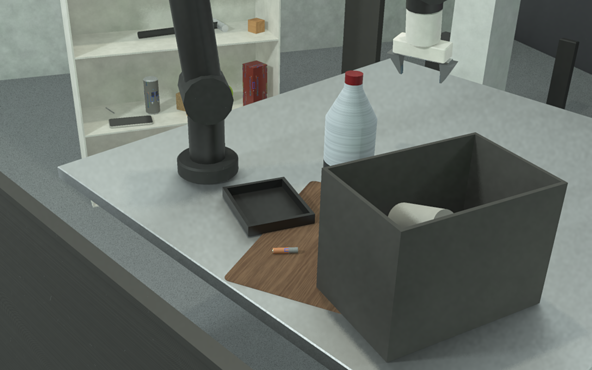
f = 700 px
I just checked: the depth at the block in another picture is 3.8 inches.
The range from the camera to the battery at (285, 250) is 48.4 inches.
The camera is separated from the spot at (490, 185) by 45.7 inches.
